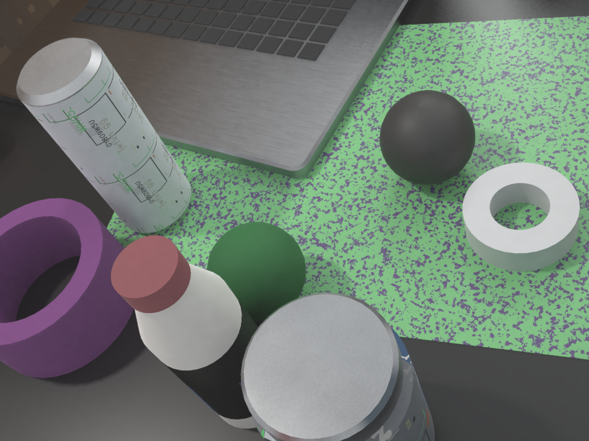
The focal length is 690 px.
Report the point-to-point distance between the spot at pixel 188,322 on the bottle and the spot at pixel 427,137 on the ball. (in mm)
178 millimeters.
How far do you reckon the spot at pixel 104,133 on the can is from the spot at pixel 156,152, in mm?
45 millimeters.
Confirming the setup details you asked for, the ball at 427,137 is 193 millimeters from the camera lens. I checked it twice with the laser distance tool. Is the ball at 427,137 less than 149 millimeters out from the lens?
Nope.
